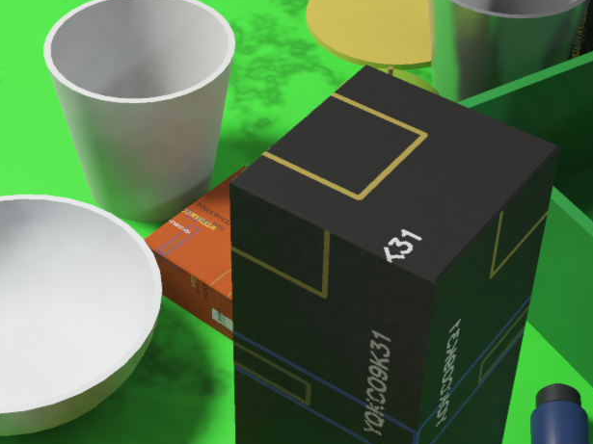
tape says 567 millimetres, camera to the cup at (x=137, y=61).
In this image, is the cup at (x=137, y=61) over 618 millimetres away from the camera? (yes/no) No
